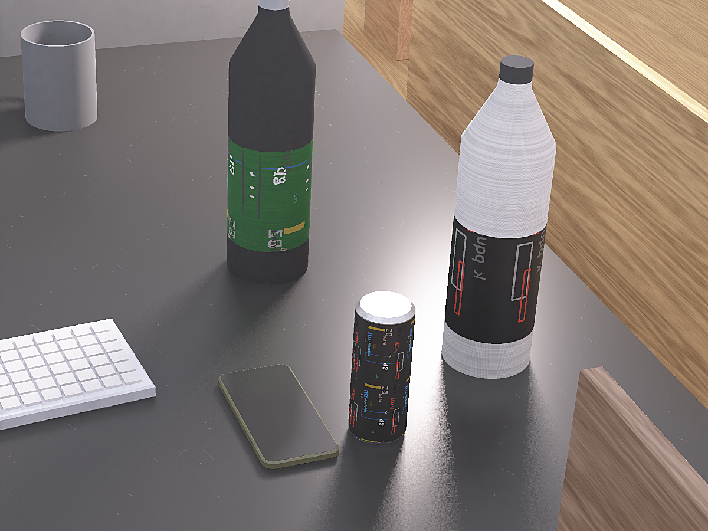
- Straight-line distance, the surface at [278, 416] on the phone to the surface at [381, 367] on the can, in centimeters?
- About 12 centimetres.
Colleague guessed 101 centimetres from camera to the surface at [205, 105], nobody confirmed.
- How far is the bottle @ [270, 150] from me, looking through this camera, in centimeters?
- The depth is 153 centimetres.
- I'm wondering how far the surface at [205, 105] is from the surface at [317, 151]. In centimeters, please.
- roughly 20 centimetres
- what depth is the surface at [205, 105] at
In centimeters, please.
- Estimated at 202 centimetres.
